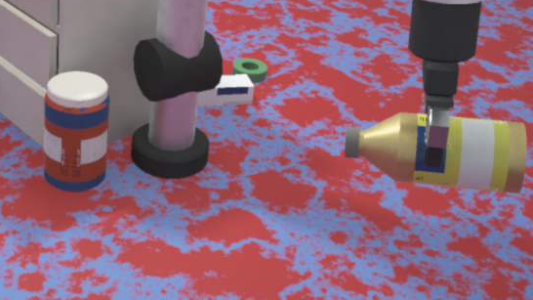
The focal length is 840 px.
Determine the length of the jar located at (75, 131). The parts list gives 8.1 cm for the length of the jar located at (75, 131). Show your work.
True size = 8.1 cm (given)
So the length is 8.1 cm.
